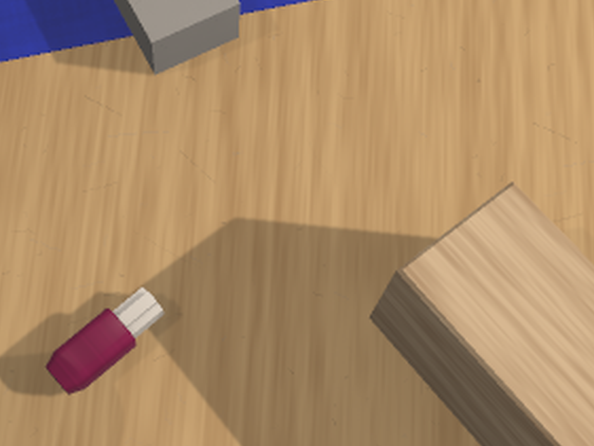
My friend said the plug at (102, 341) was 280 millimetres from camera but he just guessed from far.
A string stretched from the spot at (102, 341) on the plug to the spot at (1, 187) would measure 81 millimetres.
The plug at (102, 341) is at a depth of 337 millimetres.
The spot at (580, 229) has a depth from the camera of 385 millimetres.
